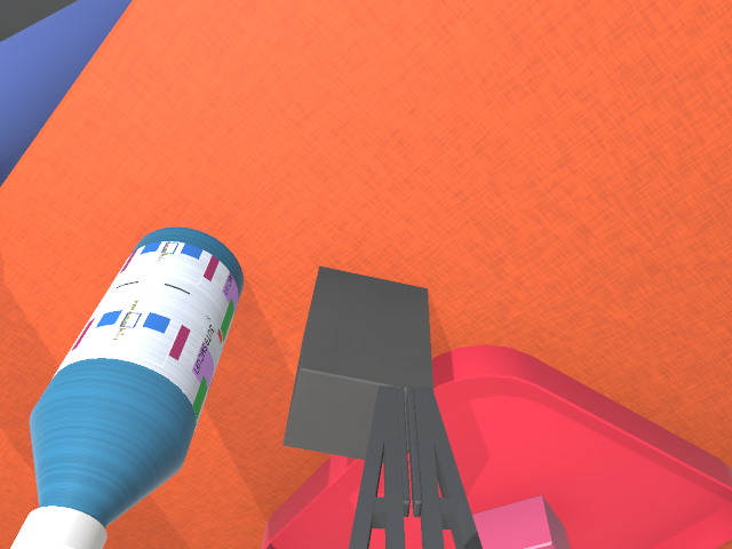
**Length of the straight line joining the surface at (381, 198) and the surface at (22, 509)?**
441 mm.

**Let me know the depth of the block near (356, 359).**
299 mm.

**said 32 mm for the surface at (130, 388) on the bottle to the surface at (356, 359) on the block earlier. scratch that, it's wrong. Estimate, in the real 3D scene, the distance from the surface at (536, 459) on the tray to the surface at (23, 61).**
466 mm.

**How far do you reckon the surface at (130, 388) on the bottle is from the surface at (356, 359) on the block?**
105 mm.

